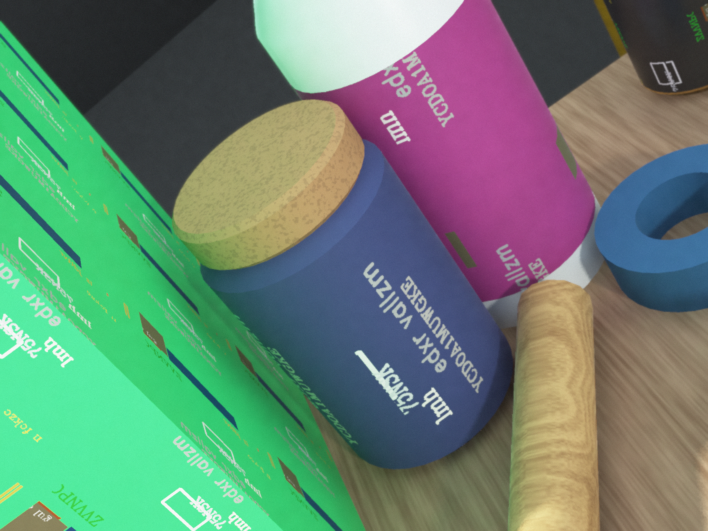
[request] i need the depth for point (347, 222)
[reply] 0.278 m
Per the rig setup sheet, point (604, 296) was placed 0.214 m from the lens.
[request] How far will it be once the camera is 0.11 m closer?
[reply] 0.104 m
